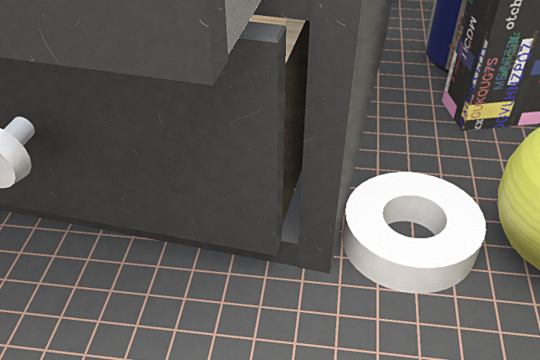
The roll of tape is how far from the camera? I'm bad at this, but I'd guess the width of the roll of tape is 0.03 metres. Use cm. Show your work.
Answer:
Actual size ≈ 6.5 cm
Edge pixels: (344, 221), (480, 244)
Size in the image = sqrt((480 - 344)^2 + (244 - 221)^2) = 138 px
Focal length ≈ 570 px
Distance from the camera = focal length * actual size / size in the image = 570 * 6.5 / 138 = 26.8 cm
